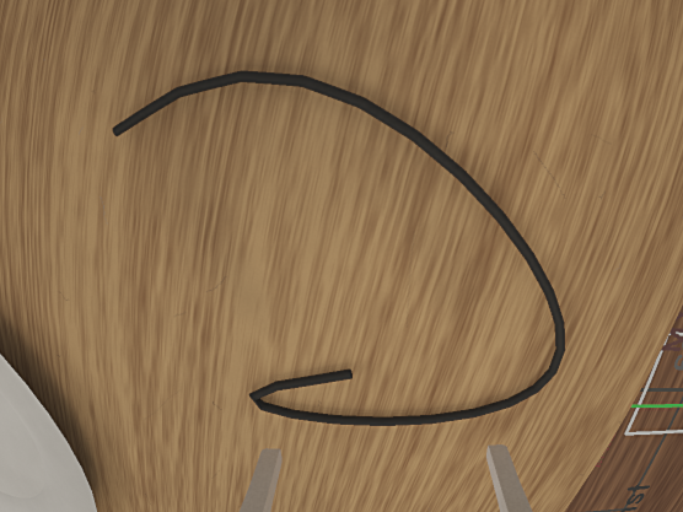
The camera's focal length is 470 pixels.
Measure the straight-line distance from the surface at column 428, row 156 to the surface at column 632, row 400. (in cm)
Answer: 13.8 centimeters.
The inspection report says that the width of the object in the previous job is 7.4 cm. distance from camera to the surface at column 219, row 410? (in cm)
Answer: 18.2 centimeters.
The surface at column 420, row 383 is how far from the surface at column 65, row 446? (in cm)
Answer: 16.6 centimeters.
